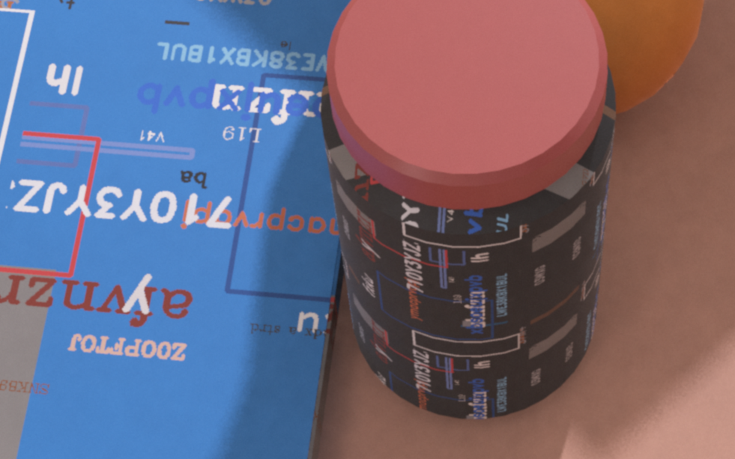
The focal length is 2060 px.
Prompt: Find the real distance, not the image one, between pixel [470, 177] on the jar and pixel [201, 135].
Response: 16.8 cm

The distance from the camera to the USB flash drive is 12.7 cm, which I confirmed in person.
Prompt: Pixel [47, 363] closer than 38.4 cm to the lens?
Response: nope

